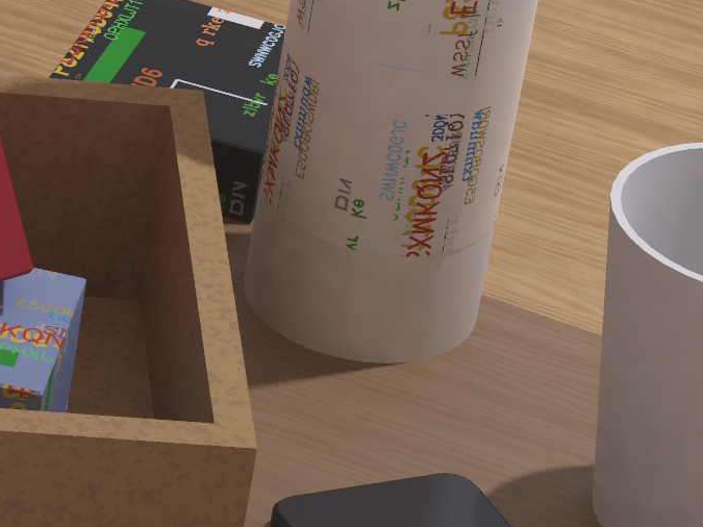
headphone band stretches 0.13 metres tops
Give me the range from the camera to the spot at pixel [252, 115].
~1.79 metres

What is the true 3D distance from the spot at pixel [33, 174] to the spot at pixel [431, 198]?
~0.12 metres

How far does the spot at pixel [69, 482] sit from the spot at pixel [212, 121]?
~0.27 metres

